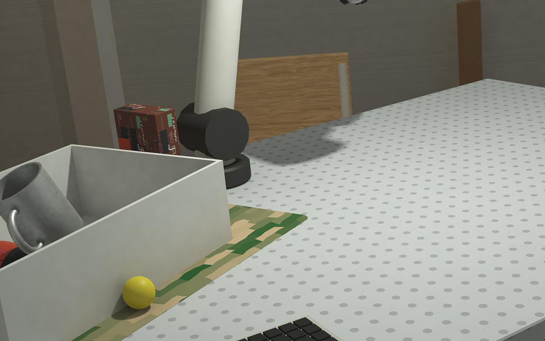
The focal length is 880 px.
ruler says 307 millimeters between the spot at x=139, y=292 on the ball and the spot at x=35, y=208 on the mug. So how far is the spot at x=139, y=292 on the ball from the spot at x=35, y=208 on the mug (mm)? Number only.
307
